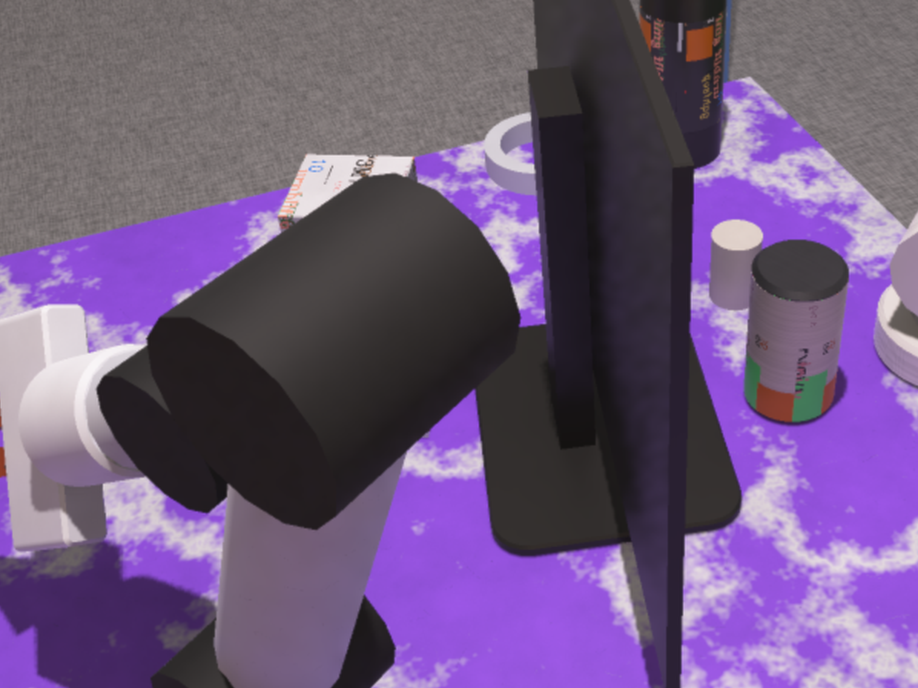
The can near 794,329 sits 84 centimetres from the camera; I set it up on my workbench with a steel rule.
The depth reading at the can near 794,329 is 84 centimetres.
